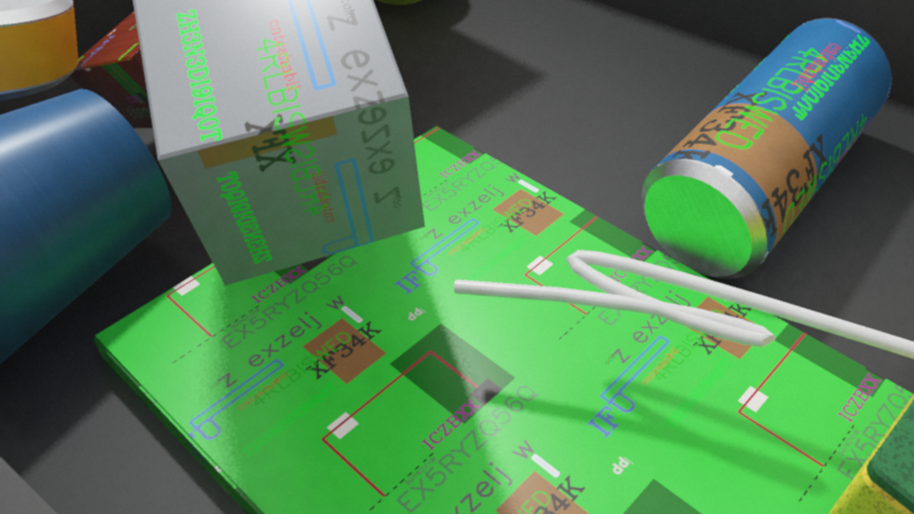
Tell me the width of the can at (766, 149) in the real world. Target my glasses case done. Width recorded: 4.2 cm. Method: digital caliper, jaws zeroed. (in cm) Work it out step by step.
Distance from the camera ≈ 35.2 cm
Edges: (725, 99), (816, 191)
Span in pixels = √((816 − 725)² + (191 − 99)²) = 129 px
Focal length ≈ 900 px
True span = distance from the camera × span in pixels / focal length = 35.2 × 129 / 900 = 5.0 cm
